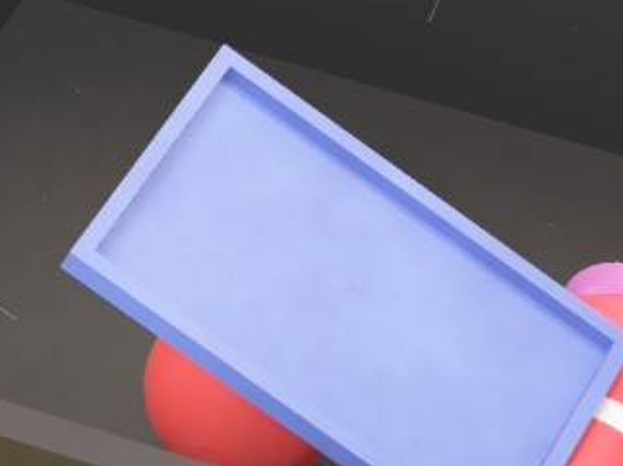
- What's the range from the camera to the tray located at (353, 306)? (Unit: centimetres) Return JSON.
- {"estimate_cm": 104.6}
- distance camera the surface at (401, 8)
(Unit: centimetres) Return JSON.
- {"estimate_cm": 122.3}
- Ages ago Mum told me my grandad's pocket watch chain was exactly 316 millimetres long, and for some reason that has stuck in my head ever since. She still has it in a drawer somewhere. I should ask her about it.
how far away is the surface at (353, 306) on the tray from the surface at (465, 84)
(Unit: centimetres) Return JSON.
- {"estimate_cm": 21.3}
